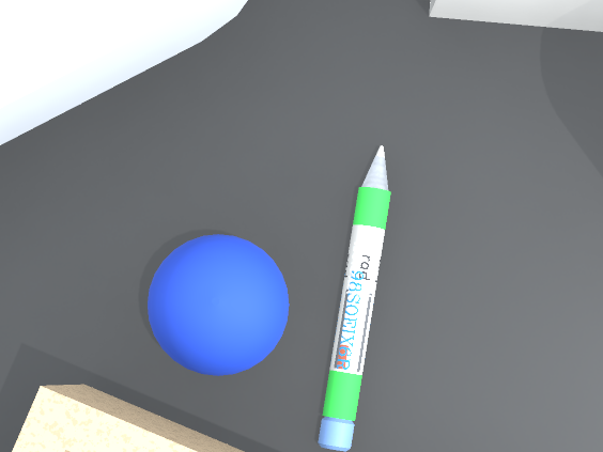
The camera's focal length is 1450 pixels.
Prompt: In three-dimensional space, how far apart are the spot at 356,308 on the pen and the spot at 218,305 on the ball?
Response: About 47 mm

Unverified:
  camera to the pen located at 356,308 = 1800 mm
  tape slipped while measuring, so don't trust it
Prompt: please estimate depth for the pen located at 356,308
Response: About 399 mm

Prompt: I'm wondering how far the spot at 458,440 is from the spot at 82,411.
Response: About 122 mm

